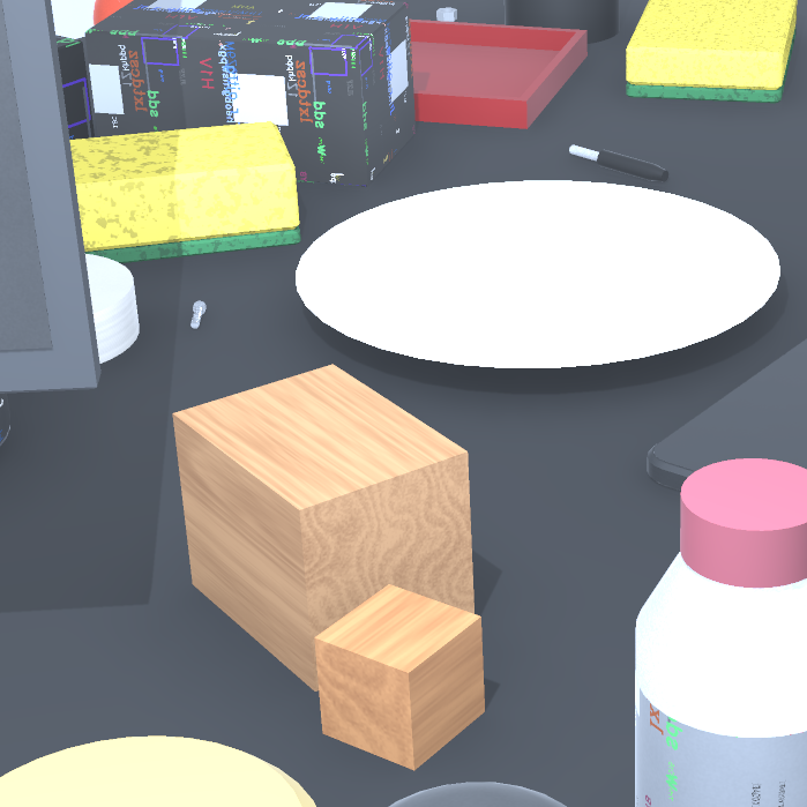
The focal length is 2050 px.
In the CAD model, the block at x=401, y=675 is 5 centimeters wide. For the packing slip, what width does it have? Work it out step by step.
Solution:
Actual span = 5.0 cm (as stated)
There's nothing to calculate: the width is 5.0 cm.
